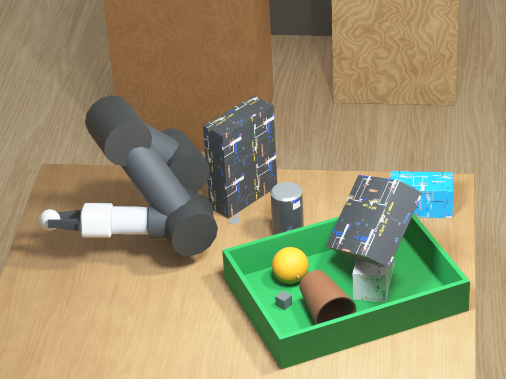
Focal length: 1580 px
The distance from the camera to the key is 336 cm.
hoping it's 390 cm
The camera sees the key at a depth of 336 cm.
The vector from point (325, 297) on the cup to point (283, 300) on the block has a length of 12 cm.
